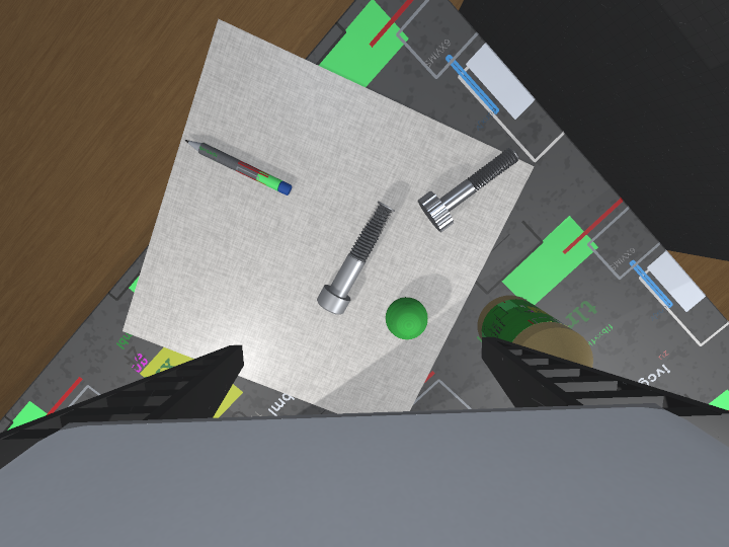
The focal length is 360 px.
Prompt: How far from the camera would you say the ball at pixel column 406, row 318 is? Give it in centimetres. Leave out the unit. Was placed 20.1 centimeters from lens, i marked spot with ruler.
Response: 20.1

